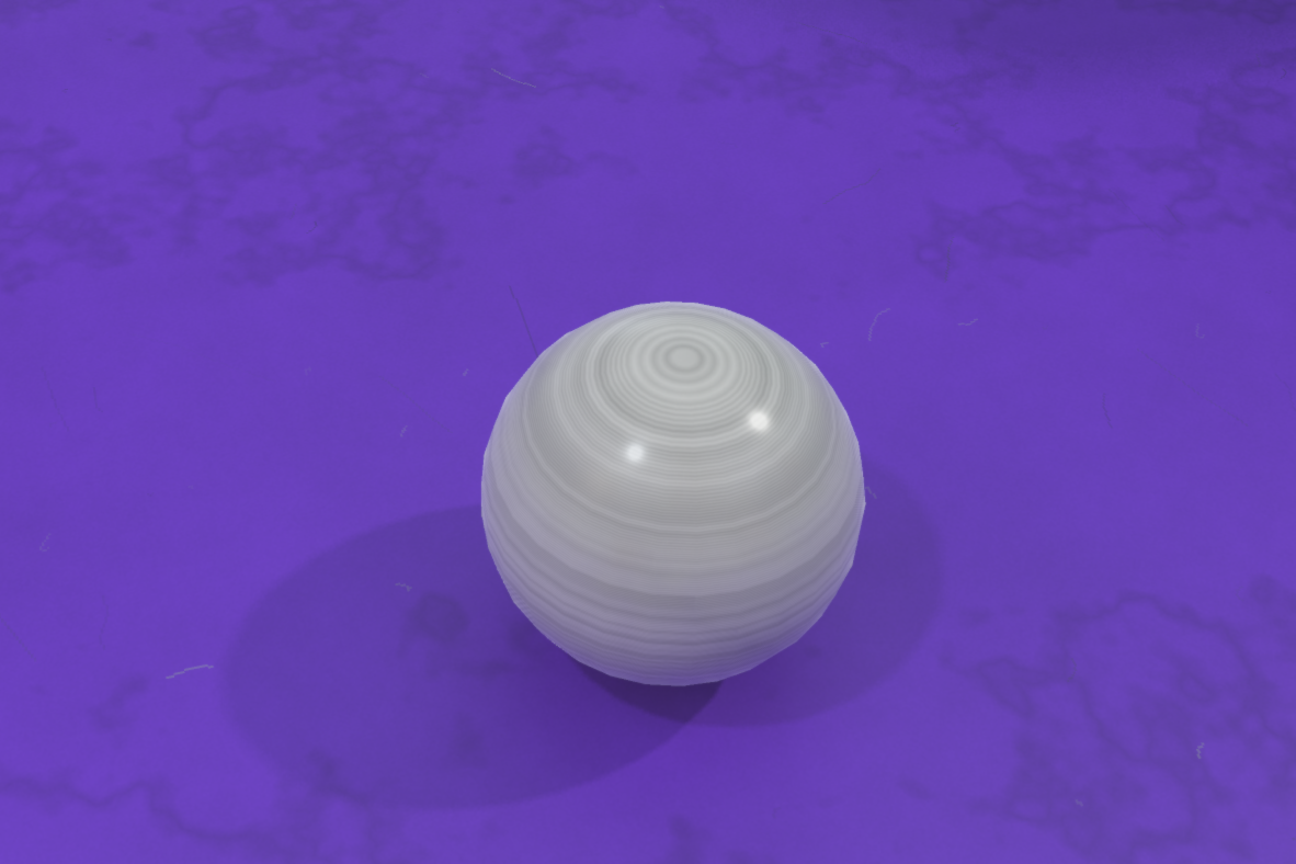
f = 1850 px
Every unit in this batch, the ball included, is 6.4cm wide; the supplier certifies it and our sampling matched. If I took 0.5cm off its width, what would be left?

5.9cm

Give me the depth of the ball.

Approx. 29.1cm

